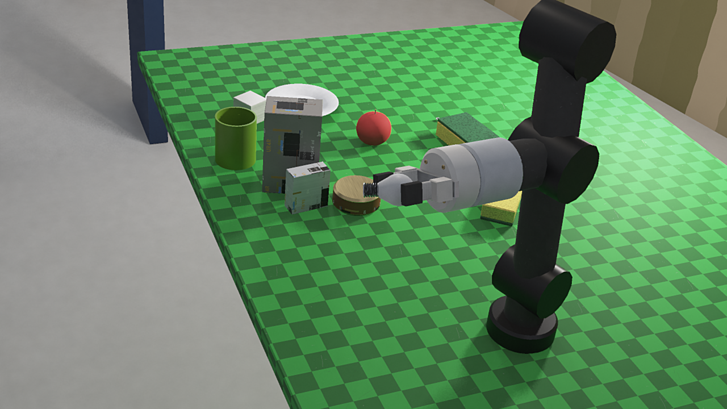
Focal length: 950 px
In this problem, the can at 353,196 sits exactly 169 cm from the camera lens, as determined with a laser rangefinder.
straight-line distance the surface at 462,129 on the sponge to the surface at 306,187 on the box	41 cm
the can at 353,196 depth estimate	169 cm
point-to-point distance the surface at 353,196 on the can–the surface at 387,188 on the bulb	63.6 cm
